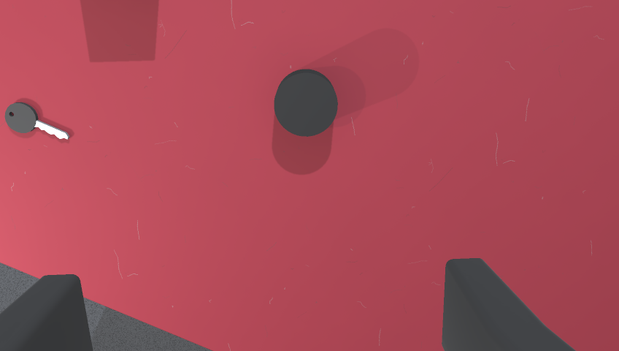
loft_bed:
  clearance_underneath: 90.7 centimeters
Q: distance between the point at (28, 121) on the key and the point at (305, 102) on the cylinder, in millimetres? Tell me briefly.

Close to 234 mm.

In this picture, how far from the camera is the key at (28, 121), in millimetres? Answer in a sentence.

Its depth is about 419 mm.

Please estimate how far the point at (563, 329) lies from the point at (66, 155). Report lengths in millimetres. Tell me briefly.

Somewhere around 494 mm.

